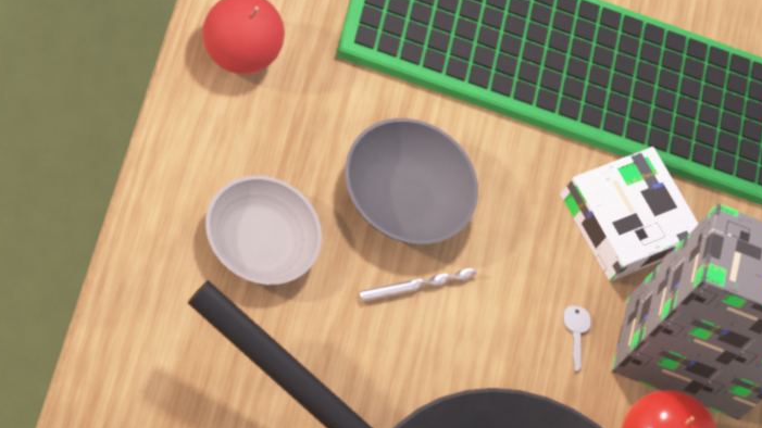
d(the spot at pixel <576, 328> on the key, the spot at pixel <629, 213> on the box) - 0.1 m
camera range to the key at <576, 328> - 1.92 m
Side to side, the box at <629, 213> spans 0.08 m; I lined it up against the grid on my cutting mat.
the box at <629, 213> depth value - 1.88 m
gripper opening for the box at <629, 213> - 0.08 m
